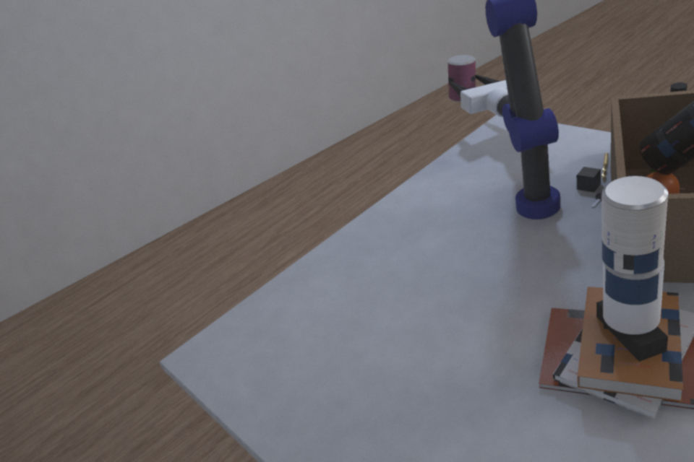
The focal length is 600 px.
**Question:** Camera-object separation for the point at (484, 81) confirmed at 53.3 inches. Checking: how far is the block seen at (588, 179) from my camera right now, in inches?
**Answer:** 42 inches.

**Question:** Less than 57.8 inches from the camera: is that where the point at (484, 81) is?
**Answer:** yes

